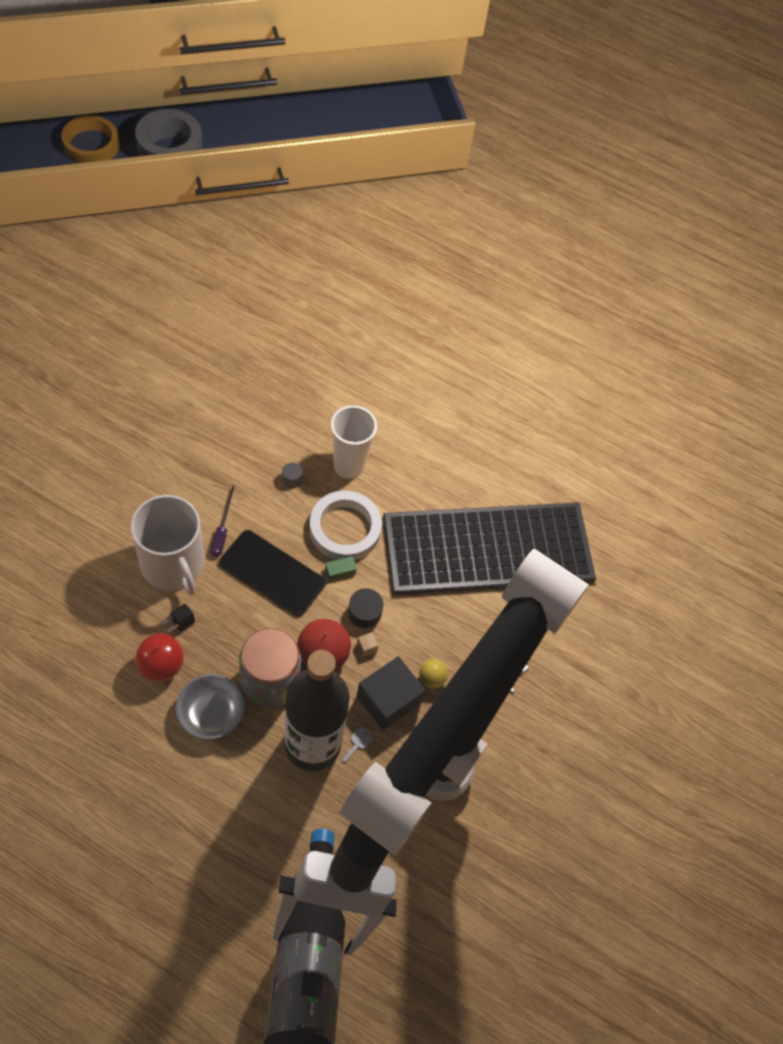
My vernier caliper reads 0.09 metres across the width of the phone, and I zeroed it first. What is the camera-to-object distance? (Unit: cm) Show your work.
Real size ≈ 9.0 cm (from the question)
Edges: (260, 591), (285, 553)
Size in pixels = √((285 - 260)² + (591 - 553)²) = 45 px
Focal length ≈ 1110 px
Distance = focal length · real size / size in pixels = 1110 · 9.0 / 45 = 222.0 cm
